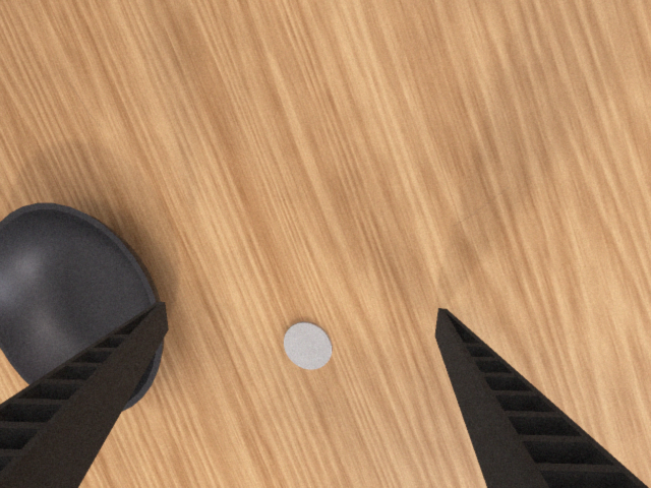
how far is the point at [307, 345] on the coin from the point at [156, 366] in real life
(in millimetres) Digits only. 70
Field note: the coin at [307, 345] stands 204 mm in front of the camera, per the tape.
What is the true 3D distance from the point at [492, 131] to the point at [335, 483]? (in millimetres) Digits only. 184
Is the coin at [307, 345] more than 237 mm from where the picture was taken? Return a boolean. false
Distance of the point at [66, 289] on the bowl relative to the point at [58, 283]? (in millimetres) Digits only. 6
